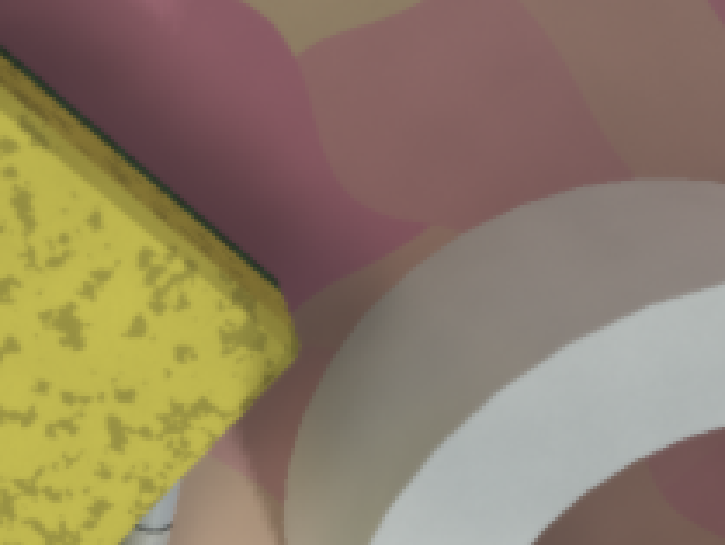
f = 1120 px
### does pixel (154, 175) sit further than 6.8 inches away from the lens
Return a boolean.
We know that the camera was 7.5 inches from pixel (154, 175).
true

